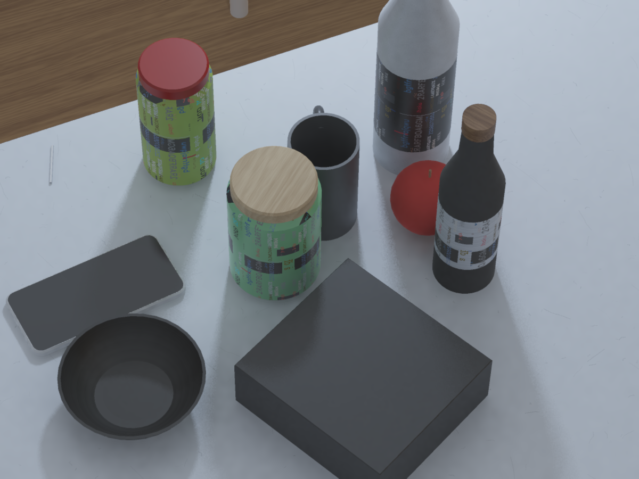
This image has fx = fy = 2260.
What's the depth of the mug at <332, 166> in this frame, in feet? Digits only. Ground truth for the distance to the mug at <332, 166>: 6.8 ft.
6.8

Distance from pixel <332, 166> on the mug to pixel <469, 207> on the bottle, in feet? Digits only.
0.5

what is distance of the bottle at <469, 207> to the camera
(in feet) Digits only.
6.6

